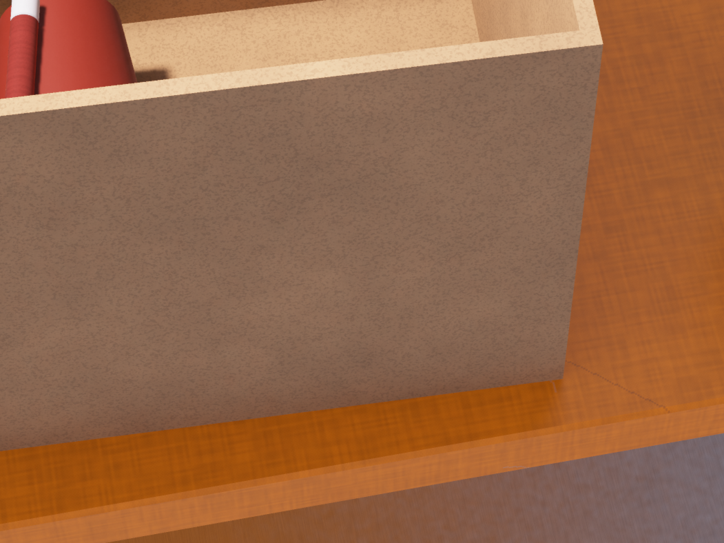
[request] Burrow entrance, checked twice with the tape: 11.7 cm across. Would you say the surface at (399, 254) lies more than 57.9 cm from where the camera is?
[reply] yes
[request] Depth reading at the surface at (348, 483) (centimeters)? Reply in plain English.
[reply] It's roughly 97.1 cm from the lens.
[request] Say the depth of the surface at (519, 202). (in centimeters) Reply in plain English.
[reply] Around 86.4 cm.
